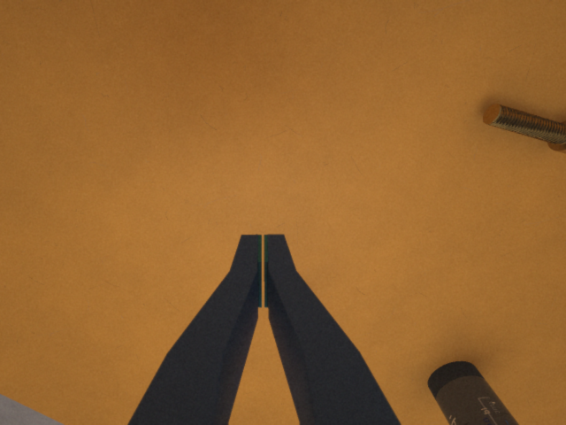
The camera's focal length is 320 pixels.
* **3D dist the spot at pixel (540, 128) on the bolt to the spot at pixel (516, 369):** 24.2 centimetres
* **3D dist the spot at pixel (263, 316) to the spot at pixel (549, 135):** 21.9 centimetres
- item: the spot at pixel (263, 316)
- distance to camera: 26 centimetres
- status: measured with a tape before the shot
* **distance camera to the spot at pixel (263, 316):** 26 centimetres
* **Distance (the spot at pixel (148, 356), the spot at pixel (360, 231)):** 20.8 centimetres
